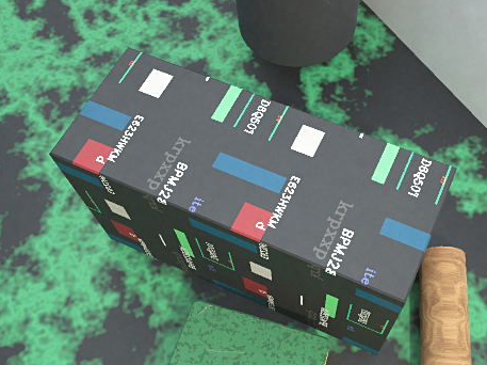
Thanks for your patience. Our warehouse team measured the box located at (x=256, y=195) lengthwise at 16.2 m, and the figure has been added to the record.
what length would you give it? That 16.2 m doesn't fit this picture. I'd estimate 16.2 cm.
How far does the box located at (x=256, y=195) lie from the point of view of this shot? 24 cm
